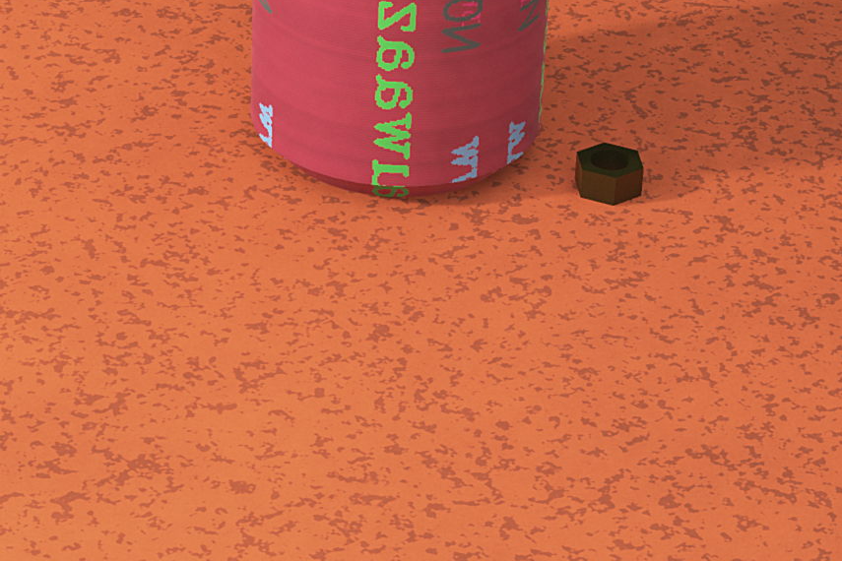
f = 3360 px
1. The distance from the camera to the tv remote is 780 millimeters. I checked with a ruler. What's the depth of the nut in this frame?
686 millimeters
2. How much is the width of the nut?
14 millimeters
